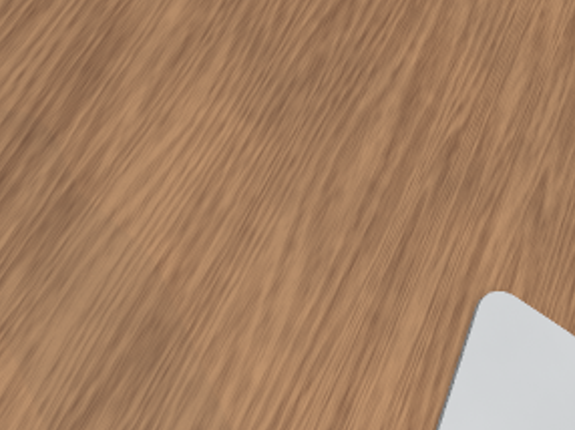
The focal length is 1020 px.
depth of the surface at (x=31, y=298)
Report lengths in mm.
About 357 mm.

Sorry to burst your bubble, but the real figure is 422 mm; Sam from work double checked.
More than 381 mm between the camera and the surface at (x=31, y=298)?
Yes.

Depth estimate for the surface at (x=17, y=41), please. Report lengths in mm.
About 475 mm.

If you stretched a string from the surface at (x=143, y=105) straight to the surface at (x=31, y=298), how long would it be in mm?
About 118 mm.

